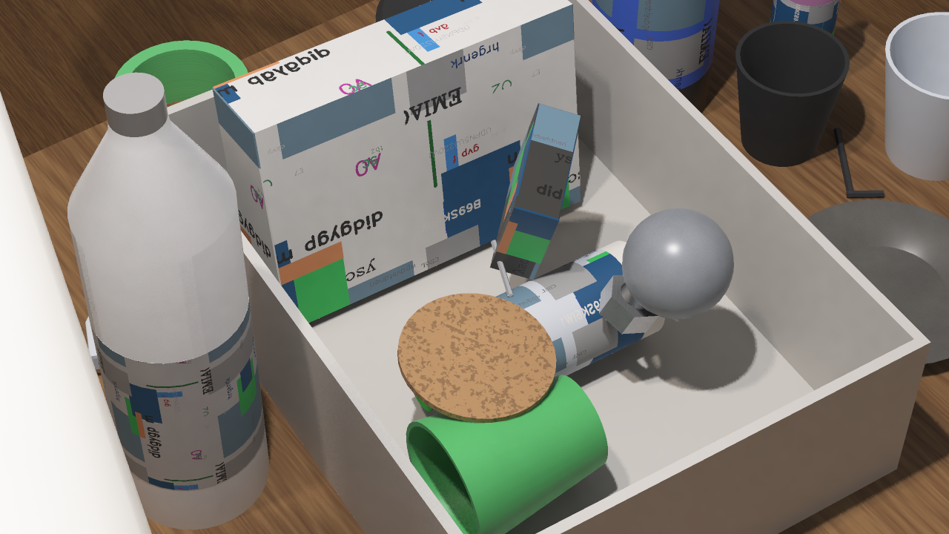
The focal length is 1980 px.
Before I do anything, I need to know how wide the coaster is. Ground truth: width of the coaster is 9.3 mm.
Roughly 9.3 cm. The 9.3 mm figure must have the wrong number or unit.
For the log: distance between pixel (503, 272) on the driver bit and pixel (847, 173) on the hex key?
29.3 cm
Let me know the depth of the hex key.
137.4 cm
